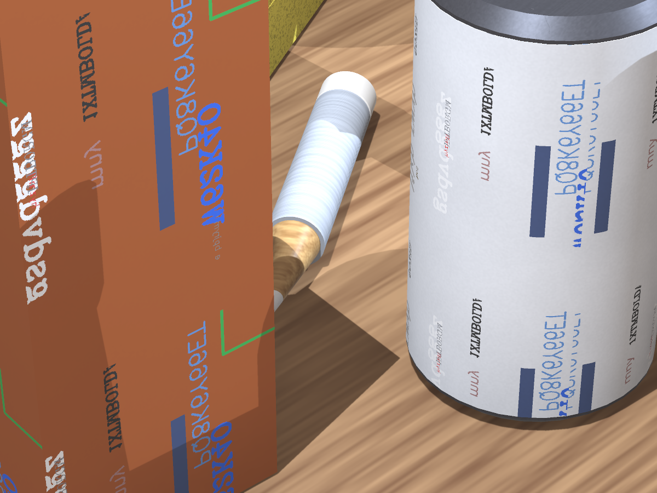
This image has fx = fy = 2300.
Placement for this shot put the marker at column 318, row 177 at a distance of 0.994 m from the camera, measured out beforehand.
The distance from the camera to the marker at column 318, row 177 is 0.994 m.
